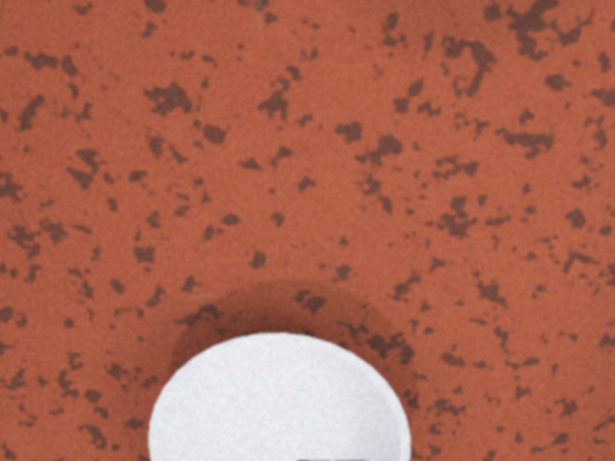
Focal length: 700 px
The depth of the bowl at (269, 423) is 26.2 cm.
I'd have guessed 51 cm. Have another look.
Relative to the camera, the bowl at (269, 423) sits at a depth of 26.2 cm.
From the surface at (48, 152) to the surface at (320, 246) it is 9.5 cm.
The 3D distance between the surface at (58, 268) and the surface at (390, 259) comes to 11.6 cm.
